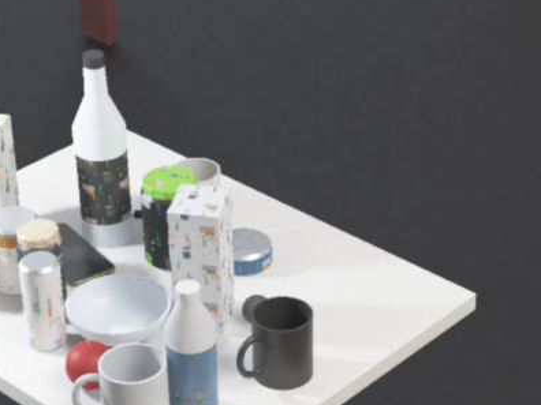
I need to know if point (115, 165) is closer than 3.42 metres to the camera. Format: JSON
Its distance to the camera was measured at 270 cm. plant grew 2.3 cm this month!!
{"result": true}

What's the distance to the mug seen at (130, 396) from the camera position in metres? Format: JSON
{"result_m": 2.27}

